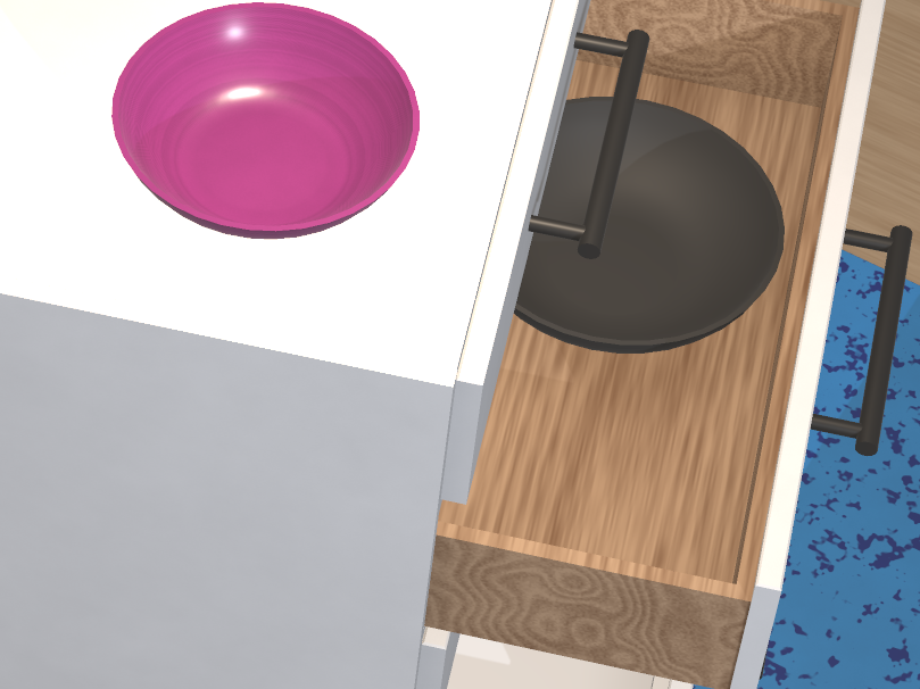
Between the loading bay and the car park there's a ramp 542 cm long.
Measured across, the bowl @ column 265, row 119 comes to 14 cm.
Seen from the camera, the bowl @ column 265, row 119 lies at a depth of 174 cm.
